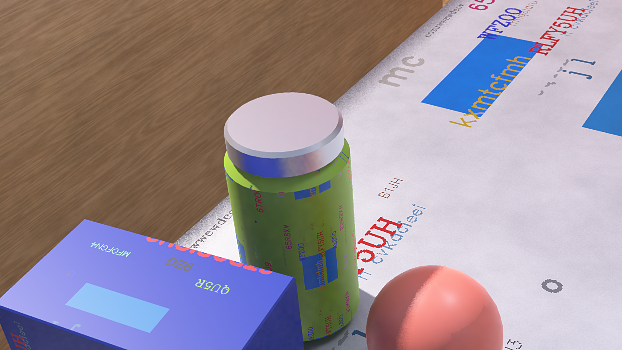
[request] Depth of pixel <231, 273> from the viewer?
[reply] 15.1 inches.
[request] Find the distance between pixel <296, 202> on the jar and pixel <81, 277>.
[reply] 4.2 inches.
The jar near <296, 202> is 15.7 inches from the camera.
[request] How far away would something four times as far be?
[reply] 62.8 inches.
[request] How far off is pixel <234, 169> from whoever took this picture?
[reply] 16.1 inches.
